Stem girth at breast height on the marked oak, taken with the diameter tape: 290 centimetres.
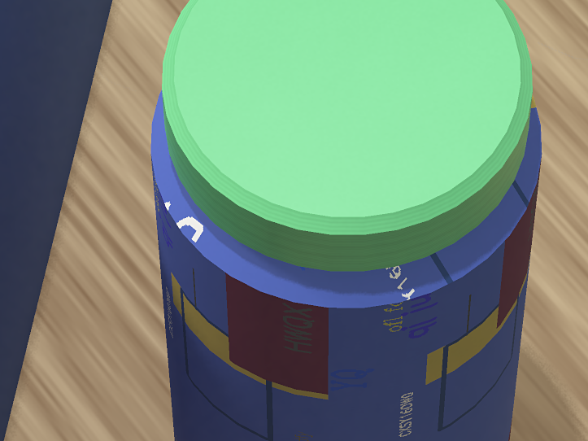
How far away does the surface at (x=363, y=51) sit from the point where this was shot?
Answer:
approximately 49.7 centimetres
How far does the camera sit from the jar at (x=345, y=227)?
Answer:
approximately 48.1 centimetres
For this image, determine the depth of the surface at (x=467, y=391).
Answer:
approximately 53.5 centimetres
